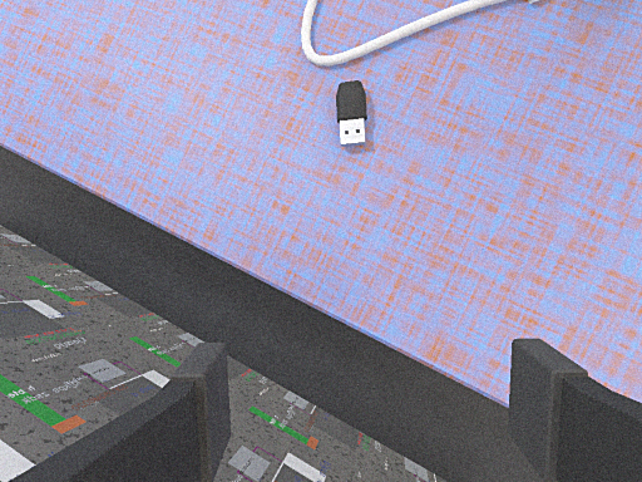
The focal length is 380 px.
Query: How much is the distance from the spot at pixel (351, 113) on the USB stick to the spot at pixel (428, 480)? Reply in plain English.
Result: I'd say 0.852 metres.
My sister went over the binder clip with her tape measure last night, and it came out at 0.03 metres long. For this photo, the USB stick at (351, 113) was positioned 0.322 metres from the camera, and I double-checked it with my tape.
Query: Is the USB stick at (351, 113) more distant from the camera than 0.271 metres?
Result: Yes.
